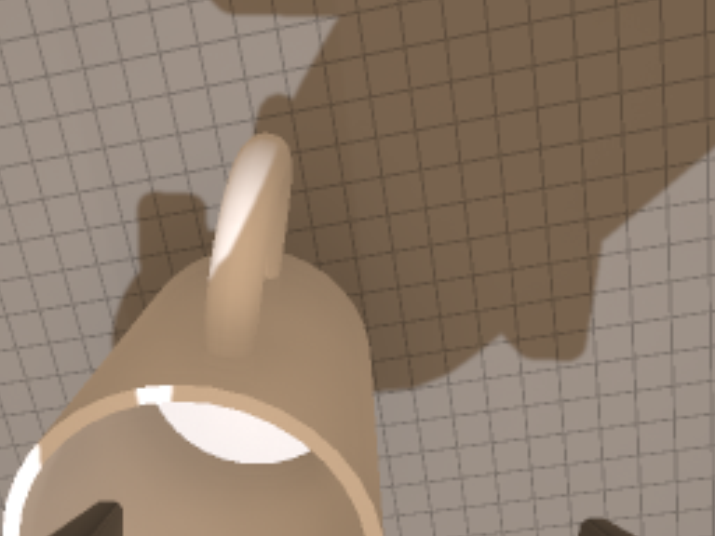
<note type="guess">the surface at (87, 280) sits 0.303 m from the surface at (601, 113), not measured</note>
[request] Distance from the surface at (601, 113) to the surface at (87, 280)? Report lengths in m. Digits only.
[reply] 0.147
